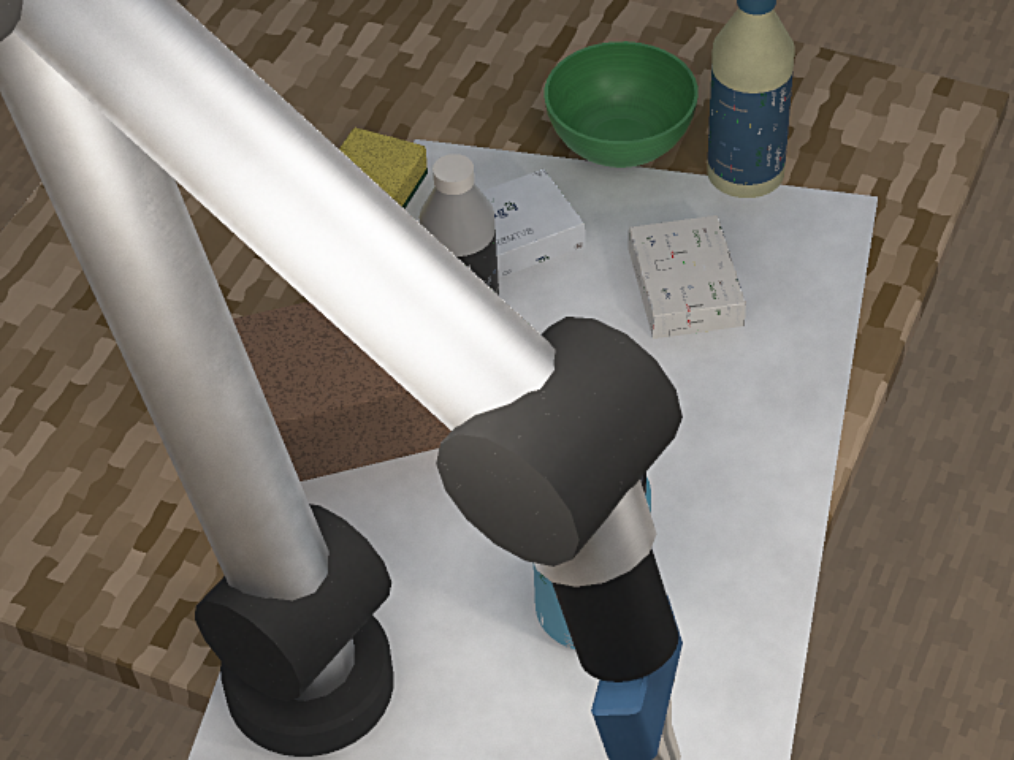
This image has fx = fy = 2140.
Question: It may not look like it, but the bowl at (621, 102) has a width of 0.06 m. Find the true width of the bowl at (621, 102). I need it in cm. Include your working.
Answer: Physical span: about 6.0 cm (as stated)
No estimate is needed, so the answer is 6.0 cm.
